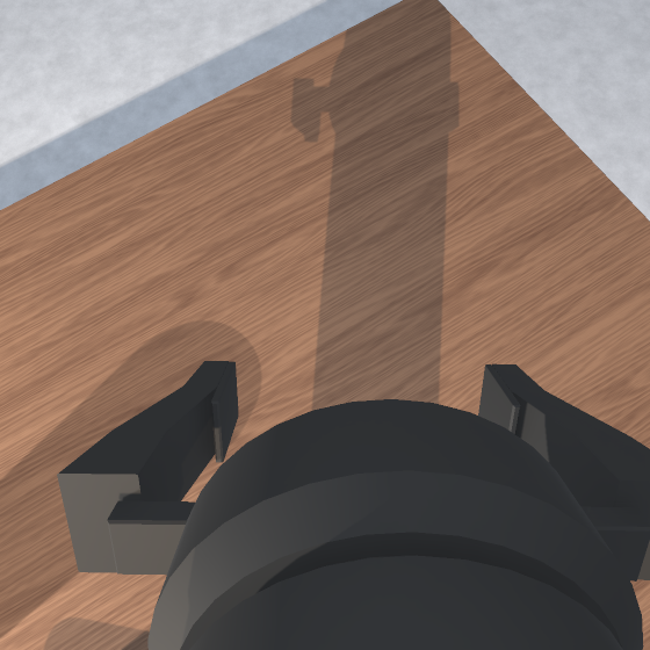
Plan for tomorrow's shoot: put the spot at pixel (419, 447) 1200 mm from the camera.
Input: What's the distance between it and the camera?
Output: 63 mm.
